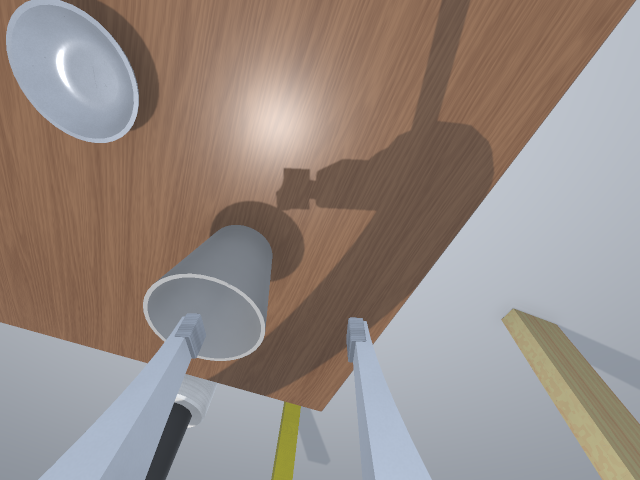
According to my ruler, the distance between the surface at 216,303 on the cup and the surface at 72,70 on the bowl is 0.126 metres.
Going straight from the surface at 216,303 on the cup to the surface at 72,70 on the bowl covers 0.126 metres.
